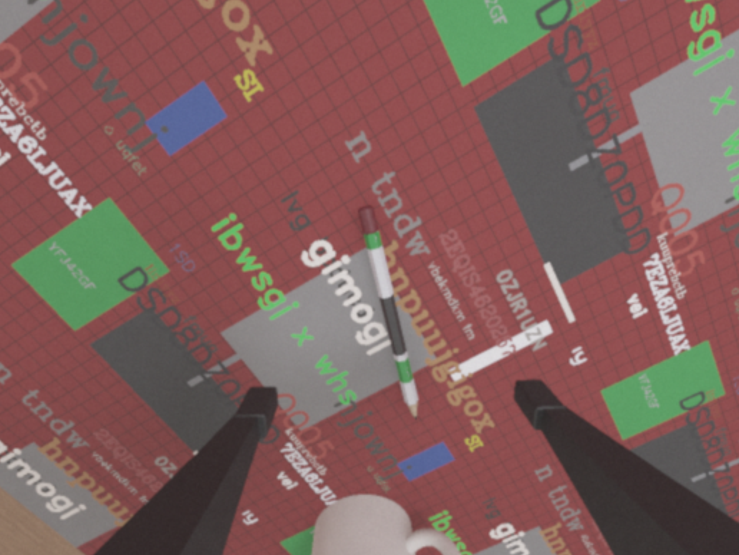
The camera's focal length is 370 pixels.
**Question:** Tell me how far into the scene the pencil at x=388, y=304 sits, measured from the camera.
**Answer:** 219 mm.

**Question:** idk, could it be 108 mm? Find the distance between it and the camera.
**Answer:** 219 mm.

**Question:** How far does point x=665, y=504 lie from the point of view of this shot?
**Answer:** 72 mm.

